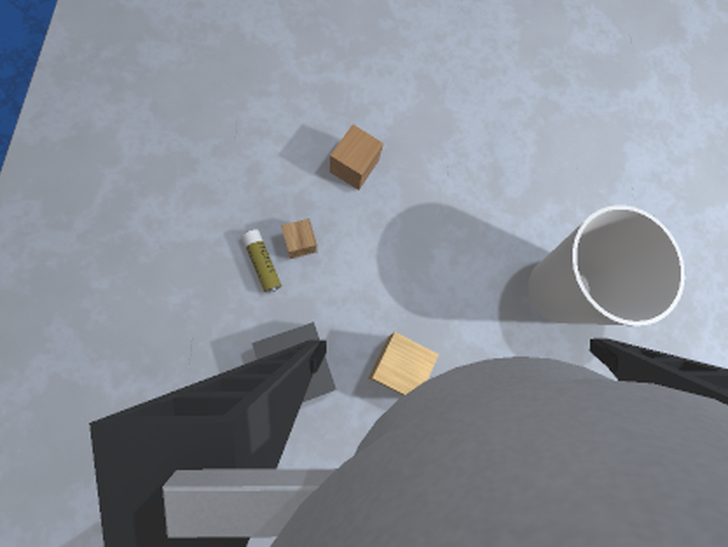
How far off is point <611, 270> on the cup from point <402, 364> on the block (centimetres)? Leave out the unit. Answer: 19.6
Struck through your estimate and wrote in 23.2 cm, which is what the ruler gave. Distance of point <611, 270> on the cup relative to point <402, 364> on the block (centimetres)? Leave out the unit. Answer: 23.2
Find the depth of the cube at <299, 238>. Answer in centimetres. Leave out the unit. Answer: 45
